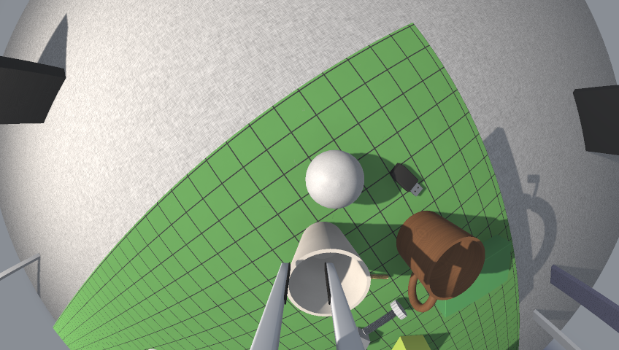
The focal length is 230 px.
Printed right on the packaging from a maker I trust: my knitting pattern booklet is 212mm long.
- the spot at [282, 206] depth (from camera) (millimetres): 240
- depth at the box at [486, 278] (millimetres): 221
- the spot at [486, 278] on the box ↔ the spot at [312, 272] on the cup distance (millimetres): 240
